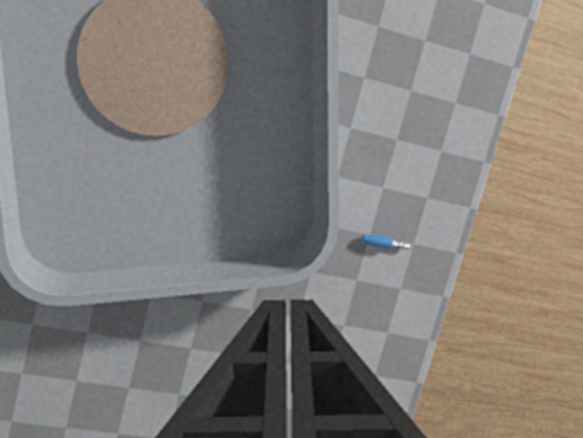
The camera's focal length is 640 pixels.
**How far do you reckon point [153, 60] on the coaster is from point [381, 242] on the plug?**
Measured in 3D, the distance from point [153, 60] on the coaster to point [381, 242] on the plug is 19.1 cm.

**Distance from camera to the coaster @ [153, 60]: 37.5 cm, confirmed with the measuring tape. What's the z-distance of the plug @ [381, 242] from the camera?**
Along the camera's viewing axis, the plug @ [381, 242] is 43.4 cm out.

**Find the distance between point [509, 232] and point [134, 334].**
Straight-line distance, point [509, 232] to point [134, 334]: 111.8 cm.

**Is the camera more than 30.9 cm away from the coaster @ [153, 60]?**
yes

